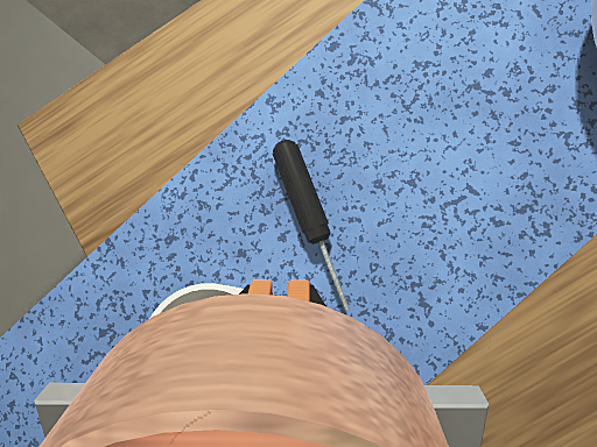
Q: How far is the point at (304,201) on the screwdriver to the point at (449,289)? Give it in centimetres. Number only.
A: 12
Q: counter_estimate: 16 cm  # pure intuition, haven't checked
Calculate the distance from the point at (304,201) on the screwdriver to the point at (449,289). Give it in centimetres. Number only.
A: 12
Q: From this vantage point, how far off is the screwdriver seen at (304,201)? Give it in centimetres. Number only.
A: 28.7
